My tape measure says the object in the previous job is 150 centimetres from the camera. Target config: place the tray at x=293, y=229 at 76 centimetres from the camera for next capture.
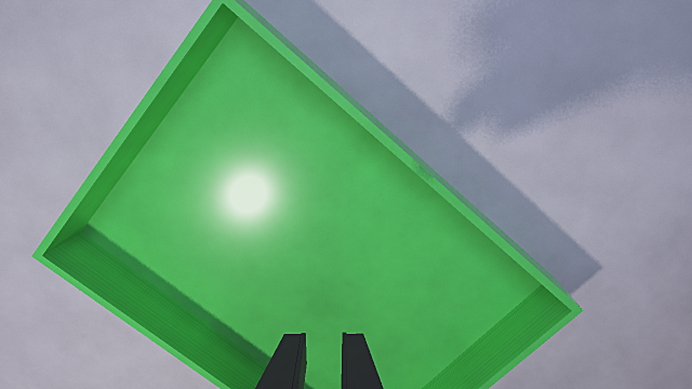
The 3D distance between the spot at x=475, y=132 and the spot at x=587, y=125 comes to 8.1 centimetres.
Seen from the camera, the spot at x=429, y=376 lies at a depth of 38.5 centimetres.
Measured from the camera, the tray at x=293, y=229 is 35 centimetres away.
